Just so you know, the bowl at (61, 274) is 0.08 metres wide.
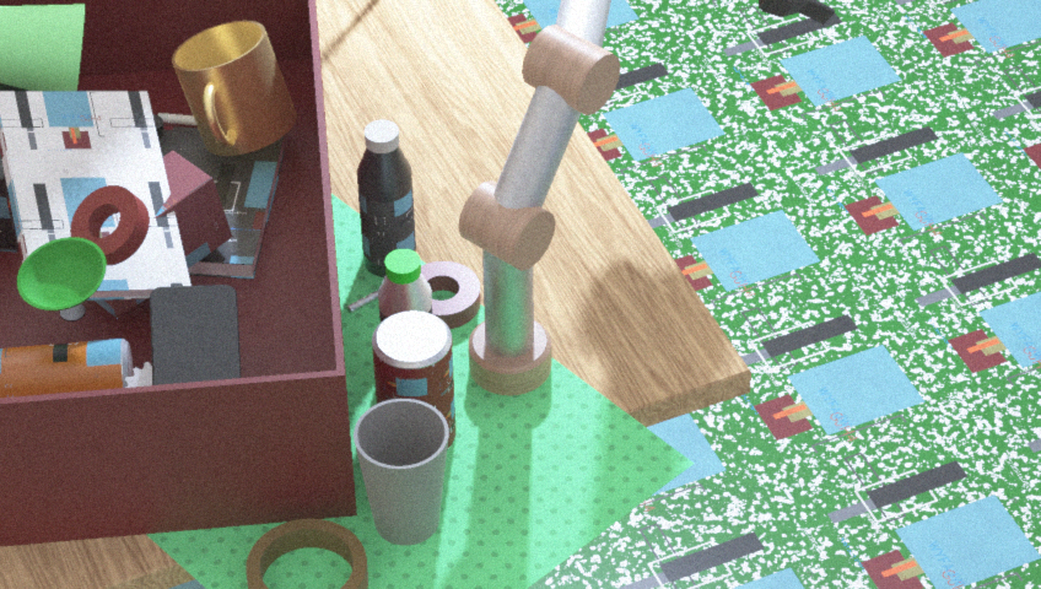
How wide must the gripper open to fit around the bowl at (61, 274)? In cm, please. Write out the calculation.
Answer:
Actual size: about 8.0 cm (your figure)
No estimate is needed, so the answer is 8.0 cm.
